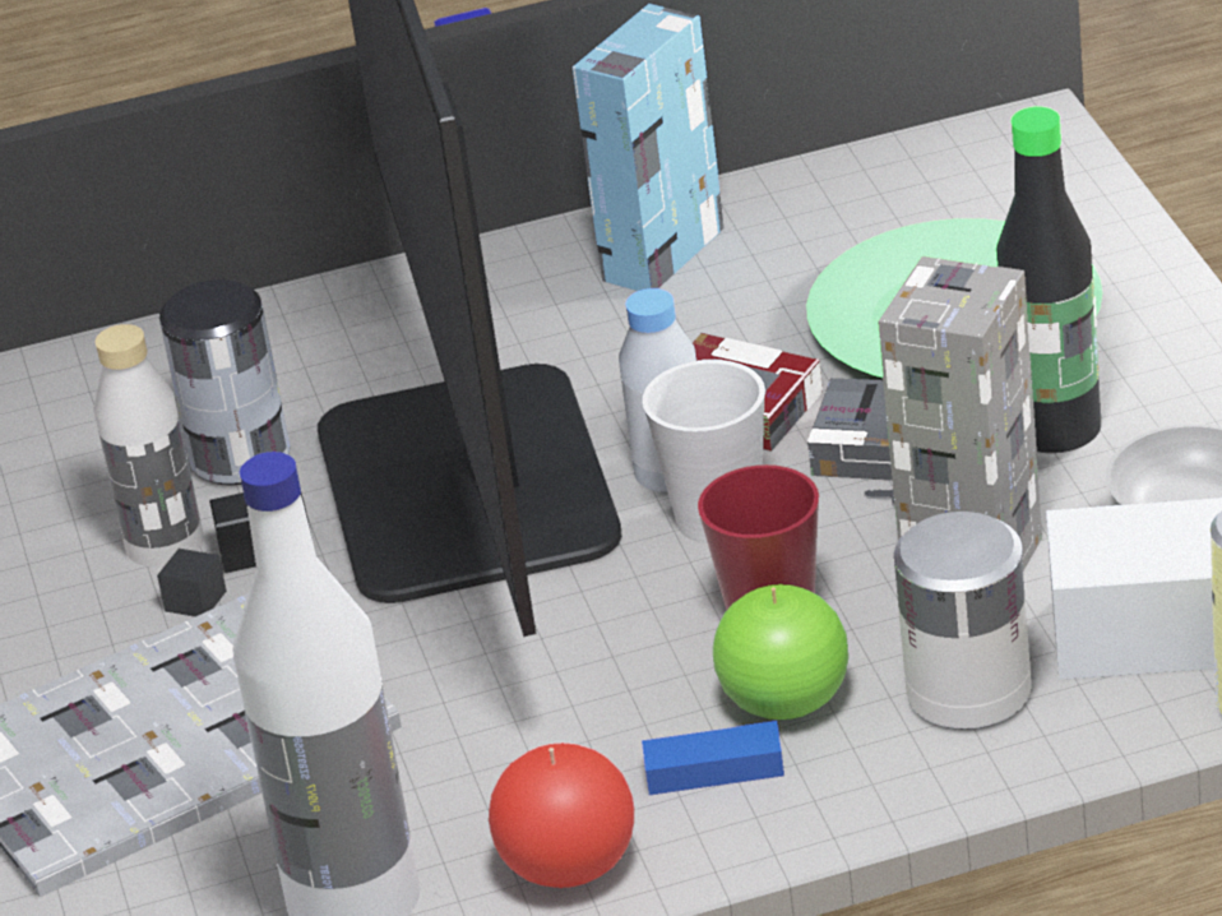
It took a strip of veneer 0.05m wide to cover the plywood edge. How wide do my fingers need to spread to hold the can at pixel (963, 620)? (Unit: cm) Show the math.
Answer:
Depth ≈ 237.0 cm
Edge pixels: (901, 625), (1026, 616)
Size in pixels = √((1026 − 901)² + (625 − 616)²) = 125 px
Focal length ≈ 4100 px
Actual size = depth × size in pixels ÷ focal length = 237.0 × 125 ÷ 4100 = 7.2 cm
